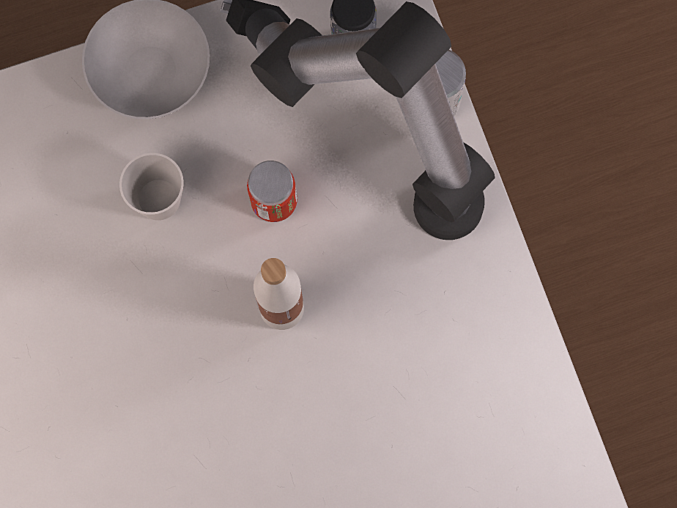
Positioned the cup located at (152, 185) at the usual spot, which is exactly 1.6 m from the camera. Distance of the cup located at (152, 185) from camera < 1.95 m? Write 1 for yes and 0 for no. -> 1
